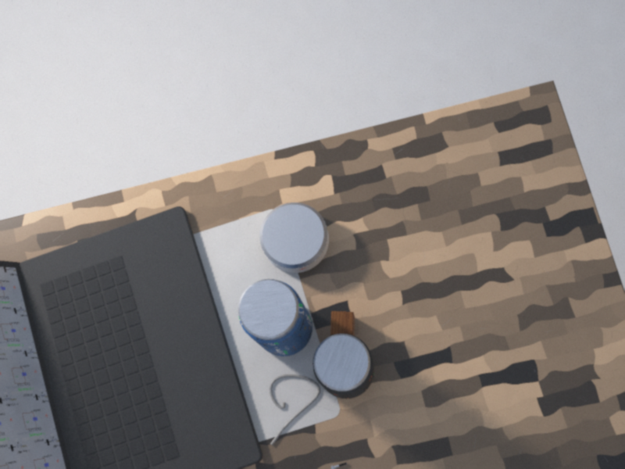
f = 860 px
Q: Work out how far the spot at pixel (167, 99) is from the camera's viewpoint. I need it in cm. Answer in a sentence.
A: Relative to the camera, the spot at pixel (167, 99) sits at a depth of 210.9 centimeters.
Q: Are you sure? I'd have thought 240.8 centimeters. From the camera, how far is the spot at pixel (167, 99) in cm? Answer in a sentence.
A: The camera depth at the spot at pixel (167, 99) is 210.9 centimeters.
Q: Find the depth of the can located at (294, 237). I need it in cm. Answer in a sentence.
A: The camera is separated from the can located at (294, 237) by 106.2 centimeters.
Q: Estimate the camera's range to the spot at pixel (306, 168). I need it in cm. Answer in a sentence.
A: The distance from the camera to the spot at pixel (306, 168) is 112.1 centimeters.
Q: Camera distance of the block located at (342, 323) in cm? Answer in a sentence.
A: Measured from the camera, the block located at (342, 323) is 102.2 centimeters away.
